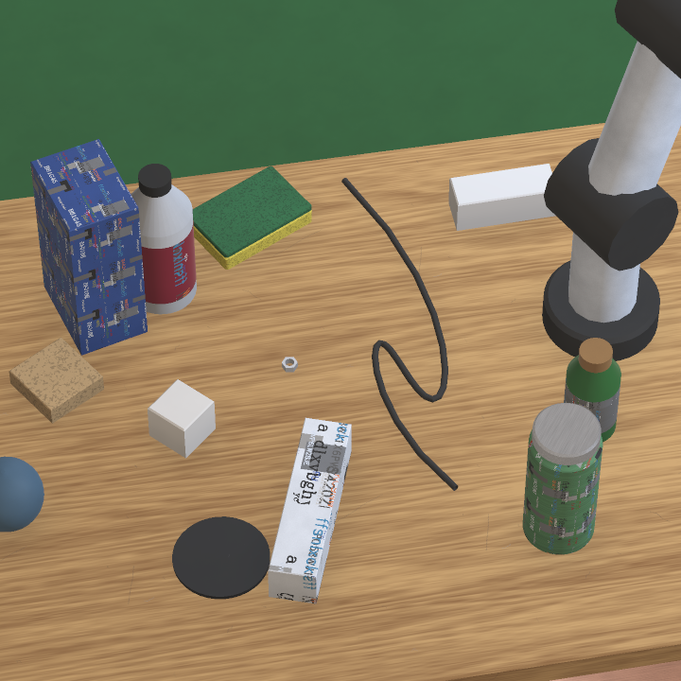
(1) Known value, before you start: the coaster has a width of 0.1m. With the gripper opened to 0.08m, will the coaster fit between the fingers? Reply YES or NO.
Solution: NO
